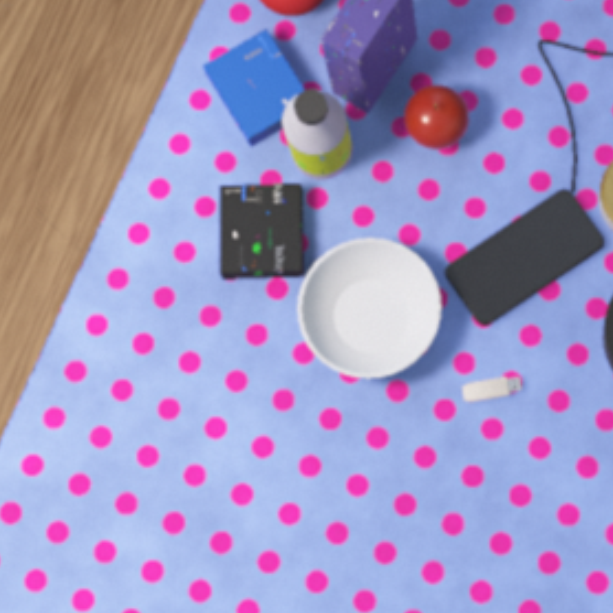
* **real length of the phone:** 0.14 m.
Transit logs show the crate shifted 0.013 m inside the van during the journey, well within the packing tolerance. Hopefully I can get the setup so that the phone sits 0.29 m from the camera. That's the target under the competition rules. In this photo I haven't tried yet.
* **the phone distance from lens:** 2.45 m.
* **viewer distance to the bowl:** 2.44 m.
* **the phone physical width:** 0.06 m.
